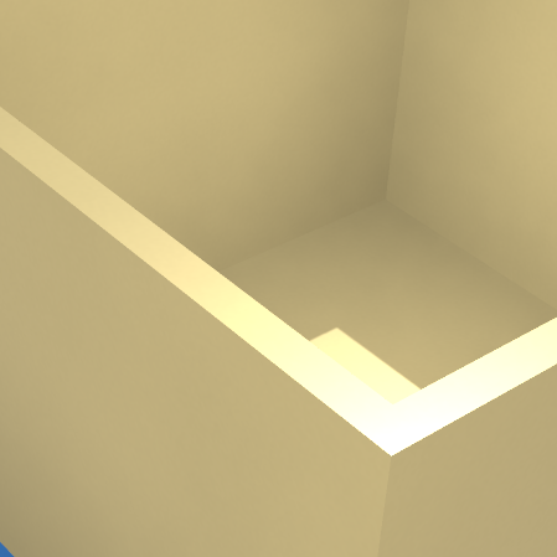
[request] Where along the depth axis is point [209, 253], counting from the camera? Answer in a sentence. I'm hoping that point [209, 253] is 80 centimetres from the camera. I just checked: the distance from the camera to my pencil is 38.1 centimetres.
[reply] The distance from the camera to point [209, 253] is 27.7 centimetres.
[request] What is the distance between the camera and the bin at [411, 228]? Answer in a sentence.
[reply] Seen from the camera, the bin at [411, 228] lies at a depth of 29.6 centimetres.
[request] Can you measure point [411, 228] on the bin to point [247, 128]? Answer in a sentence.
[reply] A string stretched from point [411, 228] on the bin to point [247, 128] would measure 4.5 centimetres.
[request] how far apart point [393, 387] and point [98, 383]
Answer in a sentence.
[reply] The Euclidean distance from point [393, 387] to point [98, 383] measures 8.2 centimetres.
